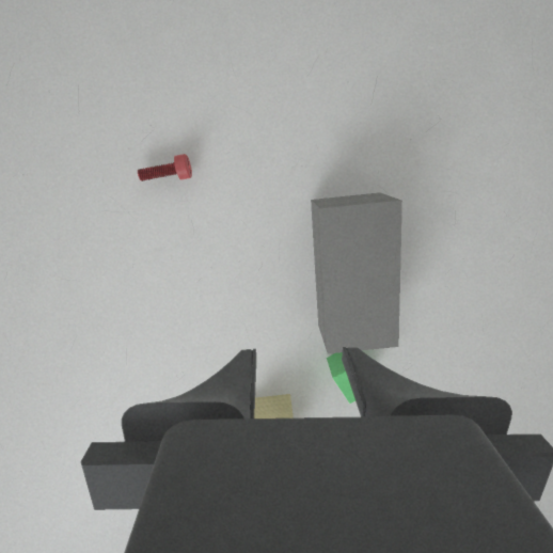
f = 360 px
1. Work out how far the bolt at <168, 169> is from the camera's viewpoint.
Approximately 8.7 inches.
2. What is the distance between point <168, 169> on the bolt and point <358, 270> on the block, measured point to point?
Approximately 5.2 inches.
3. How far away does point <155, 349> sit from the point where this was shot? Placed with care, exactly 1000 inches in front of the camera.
I think there's been a mix-up: it looks like 10.9 inches, not 1000 inches.
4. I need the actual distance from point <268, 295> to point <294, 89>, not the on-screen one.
Approximately 5.4 inches.
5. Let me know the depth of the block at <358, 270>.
Approximately 8.6 inches.
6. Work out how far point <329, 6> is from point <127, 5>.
Approximately 4.5 inches.
